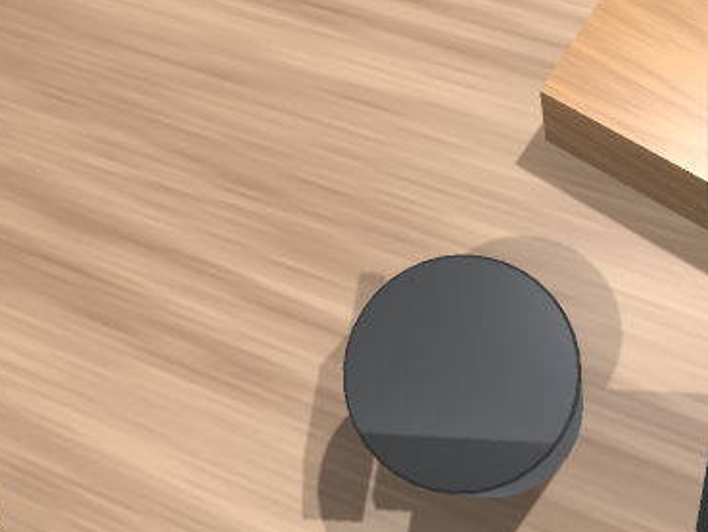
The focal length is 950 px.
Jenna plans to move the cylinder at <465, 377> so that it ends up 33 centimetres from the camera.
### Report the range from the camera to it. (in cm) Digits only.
19.8

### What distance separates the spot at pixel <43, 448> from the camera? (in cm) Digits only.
28.9

